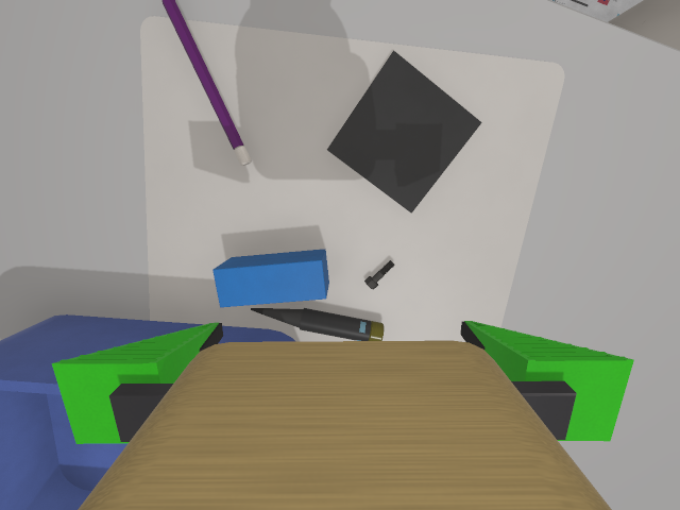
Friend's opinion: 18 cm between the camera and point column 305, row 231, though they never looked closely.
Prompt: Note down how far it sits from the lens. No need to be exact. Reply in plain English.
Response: Point column 305, row 231 sits about 25 cm away.

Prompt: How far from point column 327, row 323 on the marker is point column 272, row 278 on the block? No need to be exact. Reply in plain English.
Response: ~6 cm

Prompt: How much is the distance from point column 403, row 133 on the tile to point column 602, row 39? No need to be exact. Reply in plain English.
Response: It comes to 15 cm.

